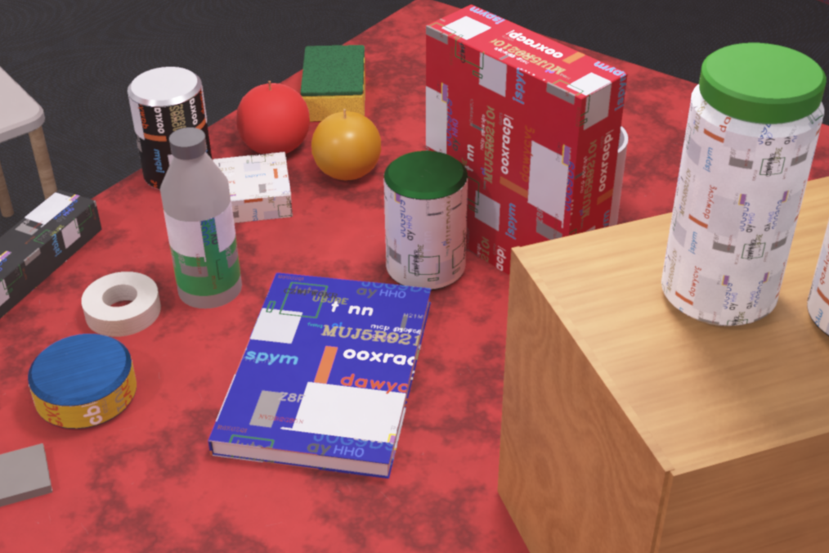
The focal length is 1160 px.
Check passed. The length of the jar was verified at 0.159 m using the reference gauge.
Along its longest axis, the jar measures 0.159 m.
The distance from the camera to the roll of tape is 1.032 m.
